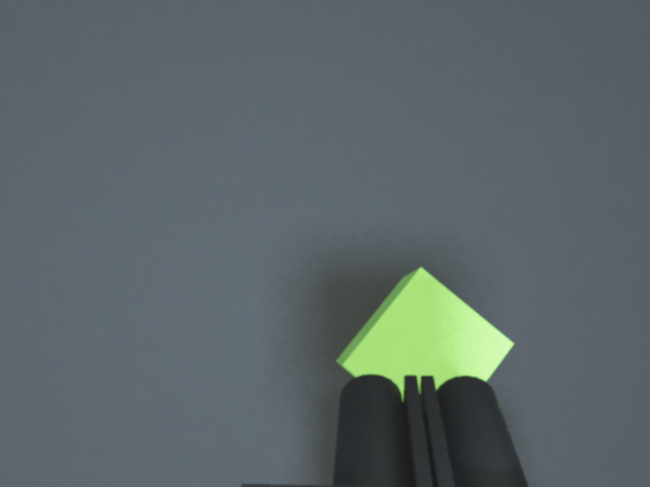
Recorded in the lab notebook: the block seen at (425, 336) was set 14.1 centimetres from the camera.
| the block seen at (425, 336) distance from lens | 14.1 centimetres |
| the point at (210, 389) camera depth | 16 centimetres |
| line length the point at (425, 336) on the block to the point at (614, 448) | 7.5 centimetres |
